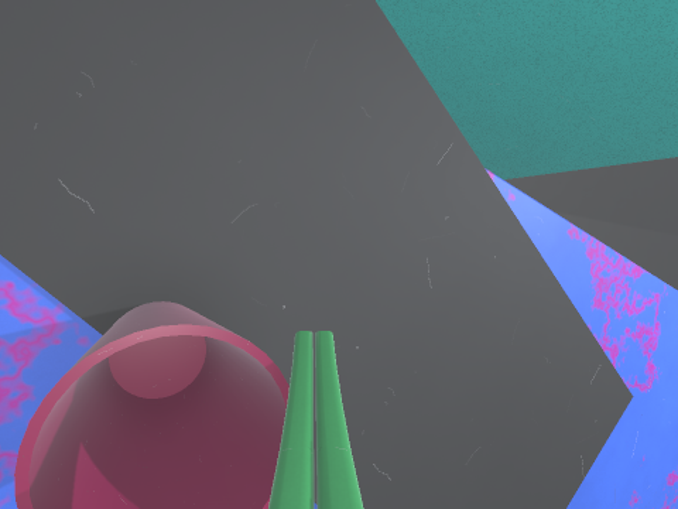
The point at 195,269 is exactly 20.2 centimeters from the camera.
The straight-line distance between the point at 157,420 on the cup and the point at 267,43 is 19.6 centimeters.
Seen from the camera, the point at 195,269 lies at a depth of 20.2 centimeters.
